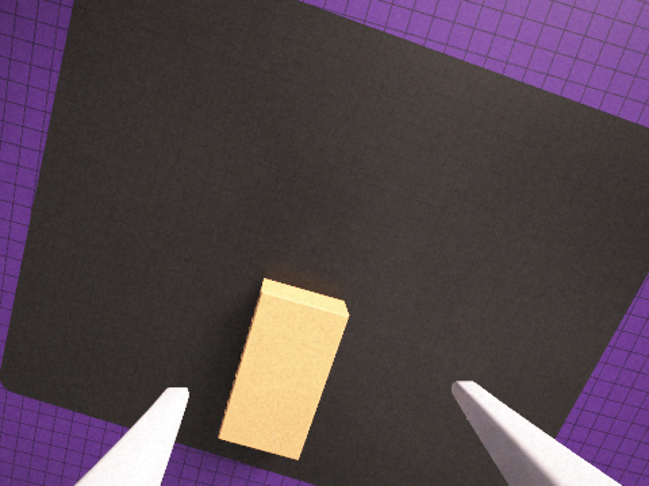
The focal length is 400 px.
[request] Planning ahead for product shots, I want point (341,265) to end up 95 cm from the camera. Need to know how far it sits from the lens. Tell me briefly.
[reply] Estimated at 22.5 cm.
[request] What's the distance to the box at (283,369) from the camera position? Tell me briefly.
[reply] 21.2 cm from the camera.
